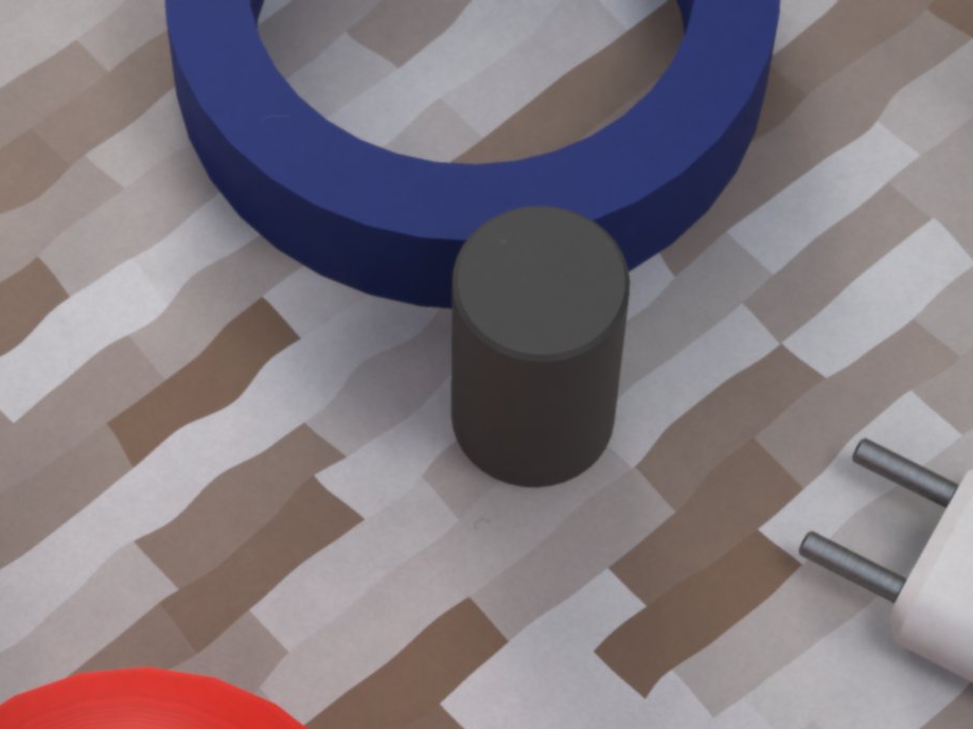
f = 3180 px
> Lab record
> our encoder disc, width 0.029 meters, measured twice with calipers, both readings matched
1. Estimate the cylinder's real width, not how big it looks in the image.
about 0.026 meters
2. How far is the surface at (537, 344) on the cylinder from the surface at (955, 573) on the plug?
about 0.077 meters
